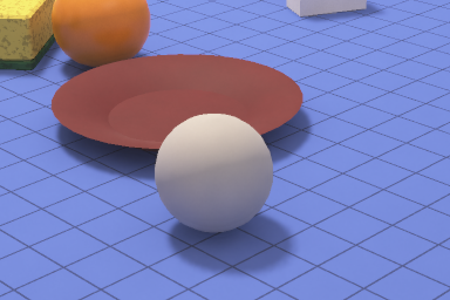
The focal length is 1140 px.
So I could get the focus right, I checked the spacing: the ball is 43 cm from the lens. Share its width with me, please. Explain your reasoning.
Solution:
Depth ≈ 43.0 cm (as stated)
Edges: (155, 172), (272, 172)
Size in the image = 272 - 155 = 117 px
Real size = depth * size in the image / focal length = 43.0 * 117 / 1140 = 4.4 cm
